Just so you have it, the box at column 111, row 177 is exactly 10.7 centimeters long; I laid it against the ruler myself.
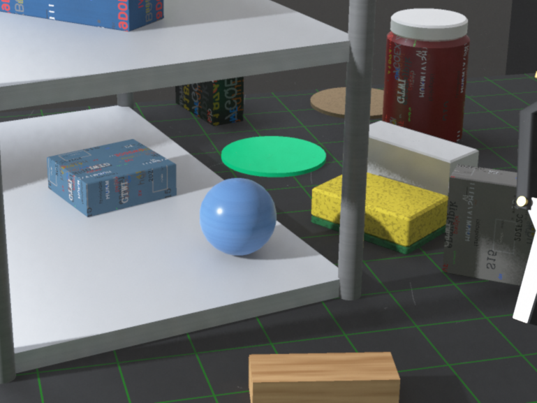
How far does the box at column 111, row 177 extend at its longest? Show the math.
Actual span = 10.7 cm (as stated)
Answer: 10.7 cm
